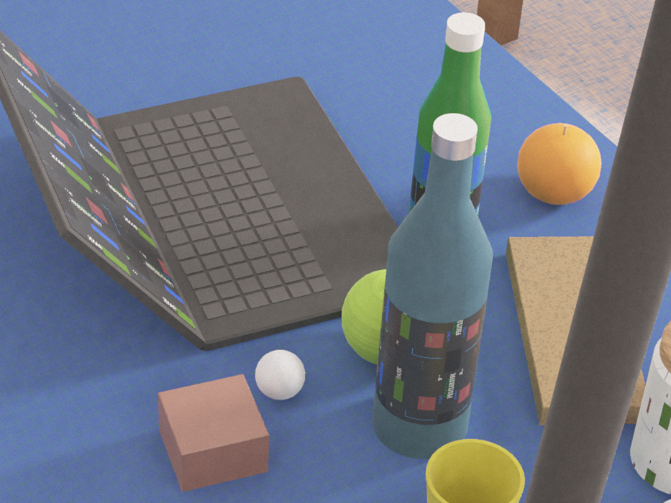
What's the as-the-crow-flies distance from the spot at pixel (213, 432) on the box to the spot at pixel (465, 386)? 0.194 metres.
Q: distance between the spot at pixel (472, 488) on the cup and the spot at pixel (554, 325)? 0.214 metres.
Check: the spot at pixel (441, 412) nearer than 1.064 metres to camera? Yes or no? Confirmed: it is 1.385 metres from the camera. No.
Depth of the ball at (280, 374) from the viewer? 1.431 metres.
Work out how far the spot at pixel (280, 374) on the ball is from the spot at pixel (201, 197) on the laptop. 0.245 metres.
